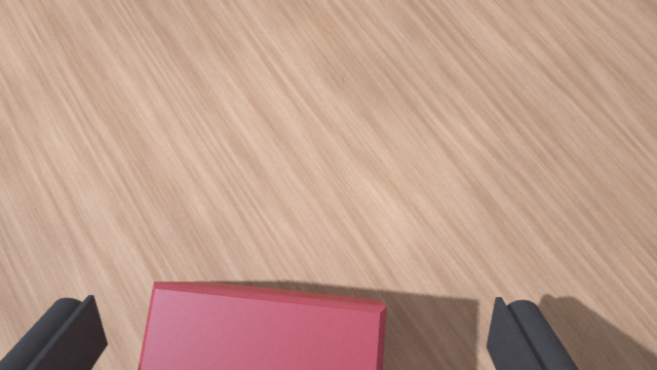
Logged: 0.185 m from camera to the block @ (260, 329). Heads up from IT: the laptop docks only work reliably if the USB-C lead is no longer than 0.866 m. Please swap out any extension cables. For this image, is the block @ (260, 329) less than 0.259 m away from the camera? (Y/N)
Y
